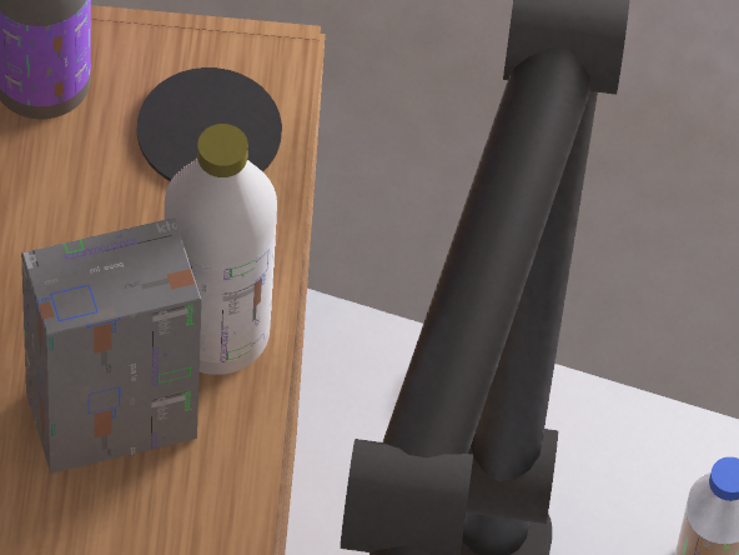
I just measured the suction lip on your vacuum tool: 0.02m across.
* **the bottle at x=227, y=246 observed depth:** 2.59m
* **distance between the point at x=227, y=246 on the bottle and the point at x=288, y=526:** 0.72m
